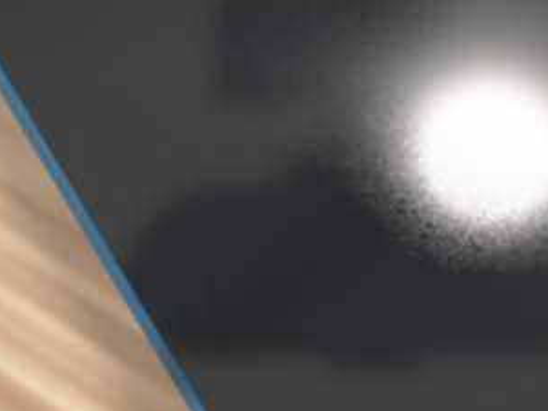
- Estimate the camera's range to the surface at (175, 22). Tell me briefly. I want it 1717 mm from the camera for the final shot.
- Depth: 115 mm.
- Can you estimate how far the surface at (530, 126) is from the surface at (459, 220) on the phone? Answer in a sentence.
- The distance is about 13 mm.
